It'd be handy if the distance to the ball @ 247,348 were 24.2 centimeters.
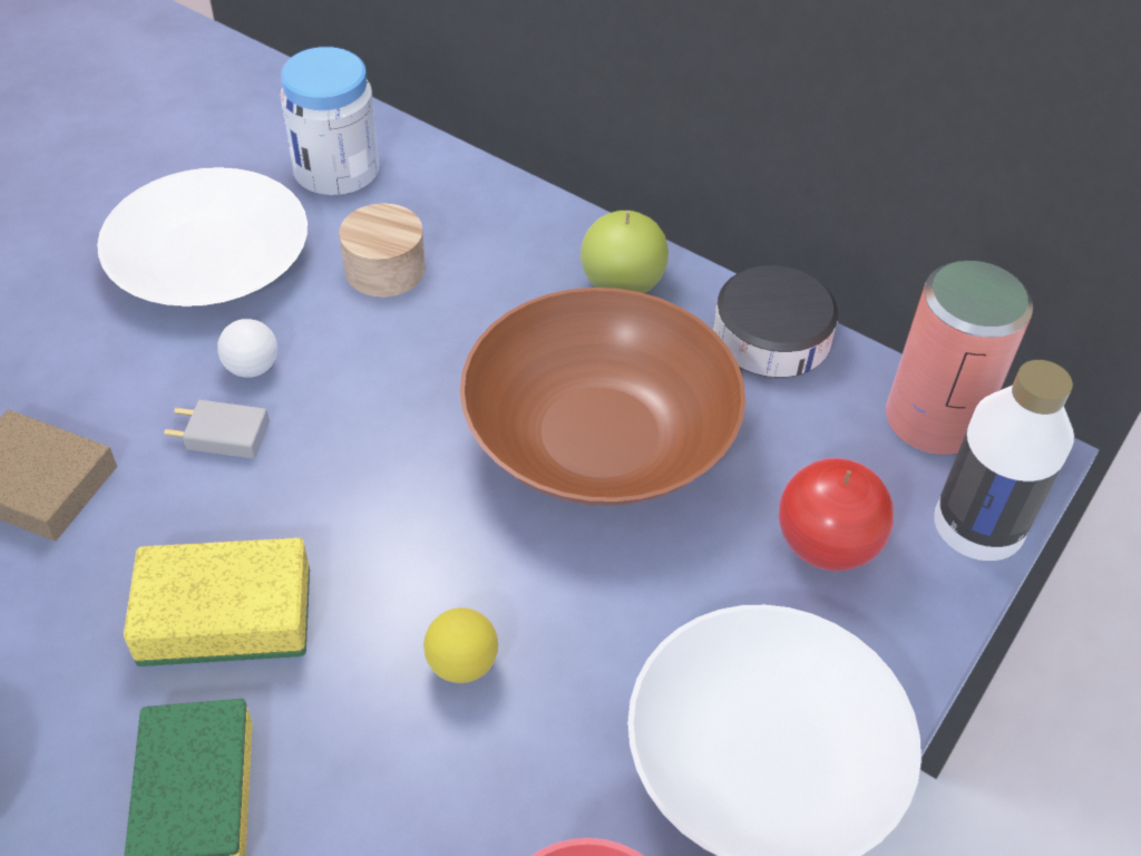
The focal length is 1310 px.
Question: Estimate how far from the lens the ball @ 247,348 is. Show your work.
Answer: Physical size ≈ 3.9 cm
Edge pixels: (226, 327), (268, 369)
Size in pixels = √((268 - 226)² + (369 - 327)²) = 59 px
Depth = focal length × physical size / size in pixels = 1310 × 3.9 / 59 = 86.6 cm
